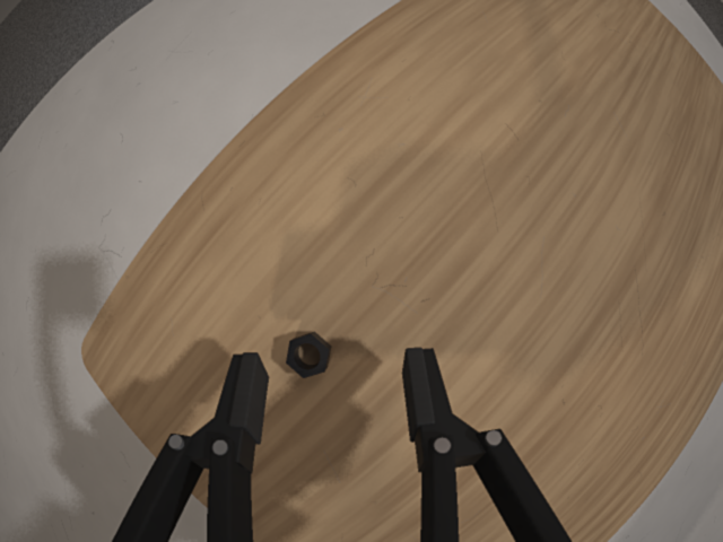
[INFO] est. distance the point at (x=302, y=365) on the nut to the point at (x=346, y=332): 2.2 centimetres.
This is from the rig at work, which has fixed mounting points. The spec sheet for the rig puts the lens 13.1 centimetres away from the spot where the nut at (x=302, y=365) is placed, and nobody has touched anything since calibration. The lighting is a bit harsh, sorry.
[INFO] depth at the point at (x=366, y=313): 13.6 centimetres.
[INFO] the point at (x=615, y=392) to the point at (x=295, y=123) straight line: 20.4 centimetres.
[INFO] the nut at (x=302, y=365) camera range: 13.1 centimetres.
